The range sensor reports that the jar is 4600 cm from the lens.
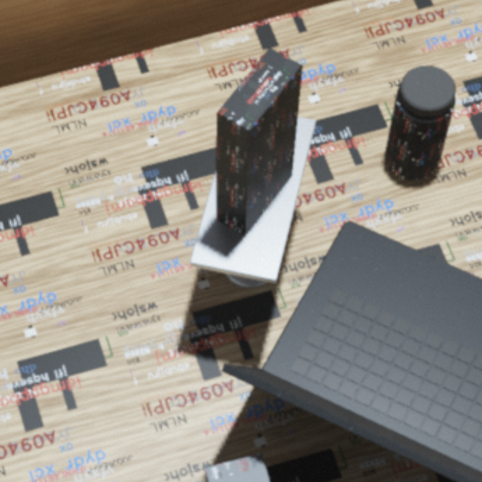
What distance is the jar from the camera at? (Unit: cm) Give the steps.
4600 cm can't be right, so I'll go by the picture.
Physical span ≈ 6.2 cm
Edge pixels: (392, 116), (447, 129)
Apparent span = √((447 − 392)² + (129 − 116)²) = 57 px
Focal length ≈ 1430 px
Distance = focal length × physical span ÷ apparent span = 1430 × 6.2 ÷ 57 = 155.5 cm
